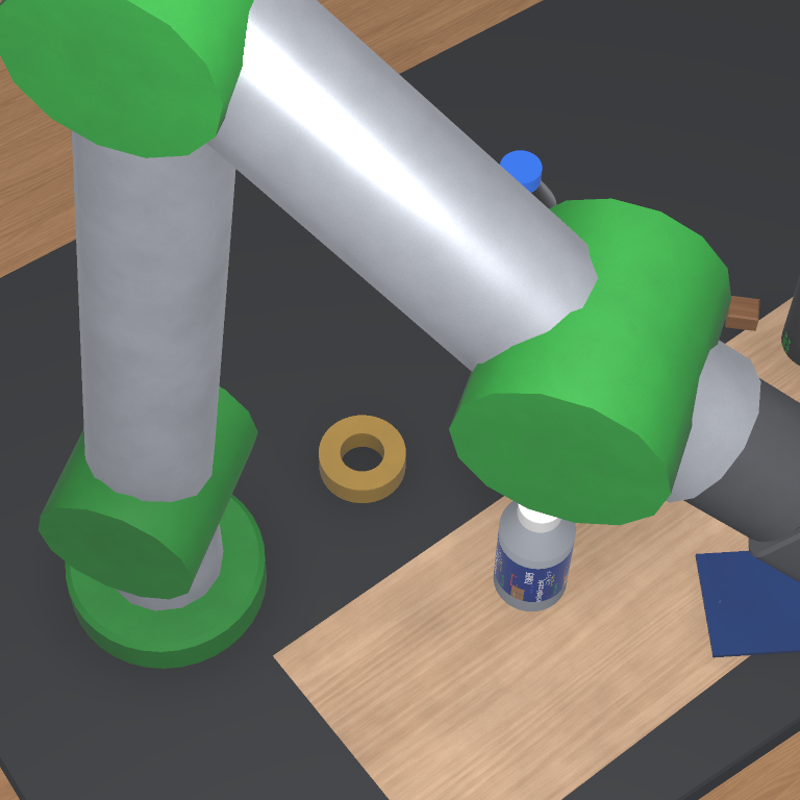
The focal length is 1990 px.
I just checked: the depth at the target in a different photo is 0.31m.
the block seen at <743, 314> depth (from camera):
1.5m
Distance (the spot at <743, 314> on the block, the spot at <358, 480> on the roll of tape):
0.32m
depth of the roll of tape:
1.43m
